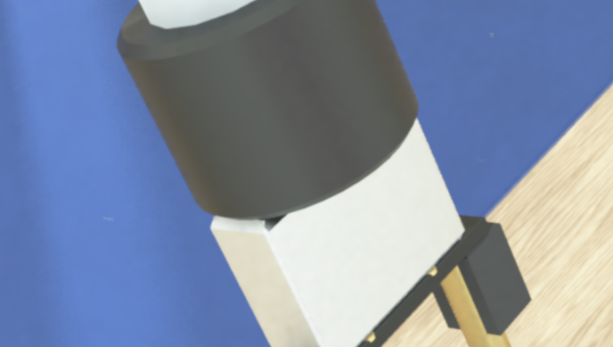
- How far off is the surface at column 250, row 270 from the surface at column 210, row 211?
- ~0.022 m.
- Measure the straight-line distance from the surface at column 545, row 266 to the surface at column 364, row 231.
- ~0.97 m.
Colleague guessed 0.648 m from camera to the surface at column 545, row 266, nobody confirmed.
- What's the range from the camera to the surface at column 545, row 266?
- ~1.424 m.
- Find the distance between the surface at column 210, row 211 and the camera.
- ~0.461 m.
